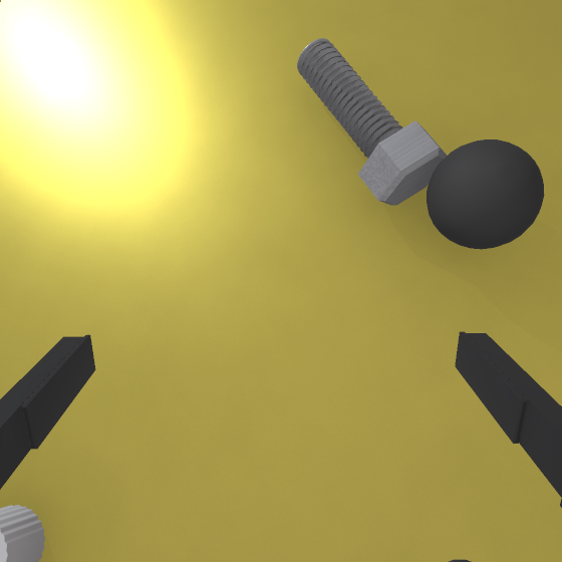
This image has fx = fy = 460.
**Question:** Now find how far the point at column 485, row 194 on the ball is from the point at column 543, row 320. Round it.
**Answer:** approximately 6 cm

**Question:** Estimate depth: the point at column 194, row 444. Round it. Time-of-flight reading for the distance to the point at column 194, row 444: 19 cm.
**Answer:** 19 cm

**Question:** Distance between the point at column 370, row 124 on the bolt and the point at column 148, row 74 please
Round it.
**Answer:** approximately 13 cm

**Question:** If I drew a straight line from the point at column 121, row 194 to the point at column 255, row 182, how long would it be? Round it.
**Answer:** approximately 7 cm

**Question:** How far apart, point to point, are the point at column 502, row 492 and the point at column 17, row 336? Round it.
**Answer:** approximately 22 cm

